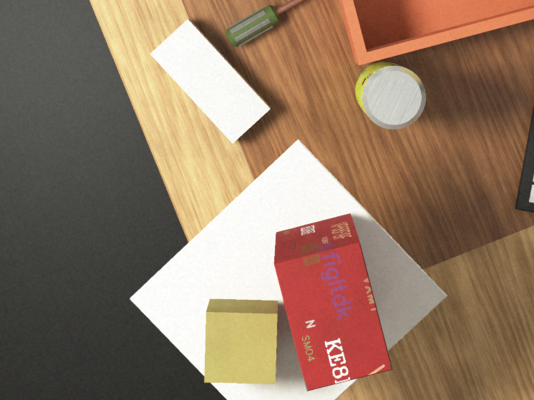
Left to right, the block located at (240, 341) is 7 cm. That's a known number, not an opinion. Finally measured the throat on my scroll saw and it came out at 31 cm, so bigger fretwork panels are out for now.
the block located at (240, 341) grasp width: 7 cm
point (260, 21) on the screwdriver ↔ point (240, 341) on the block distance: 42 cm
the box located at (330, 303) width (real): 8 cm
